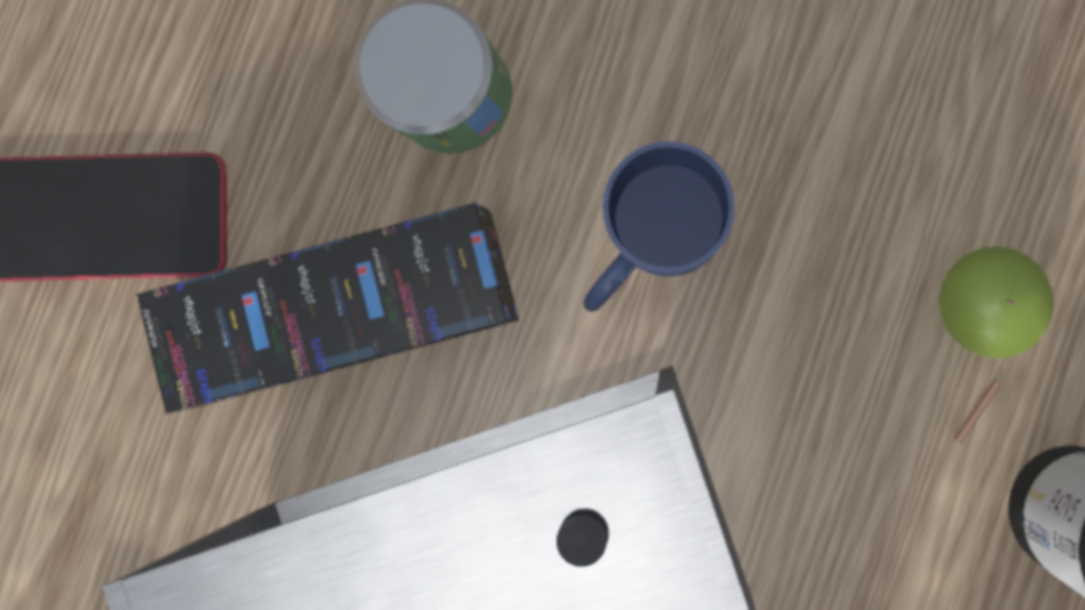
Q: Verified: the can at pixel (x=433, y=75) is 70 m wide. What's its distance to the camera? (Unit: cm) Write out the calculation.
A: 70 m can't be right, so I'll go by the picture.
Actual size ≈ 7.0 cm
Edge pixels: (388, 123), (481, 30)
Size in pixels = √((481 - 388)² + (123 - 30)²) = 132 px
Focal length ≈ 1450 px
Depth = focal length × actual size / size in pixels = 1450 × 7.0 / 132 = 76.9 cm
